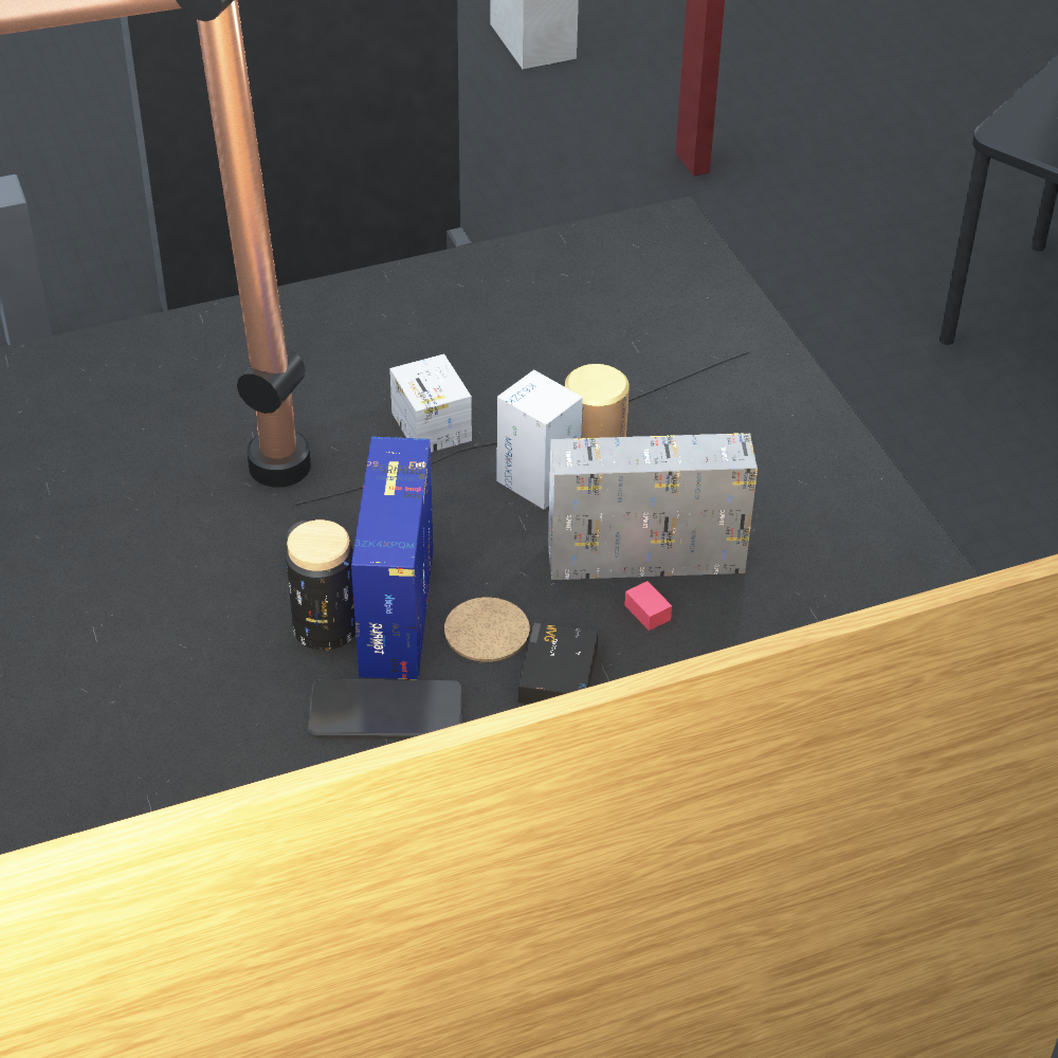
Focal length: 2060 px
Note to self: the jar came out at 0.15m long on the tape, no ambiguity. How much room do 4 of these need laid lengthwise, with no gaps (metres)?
0.6
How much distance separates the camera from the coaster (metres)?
2.34
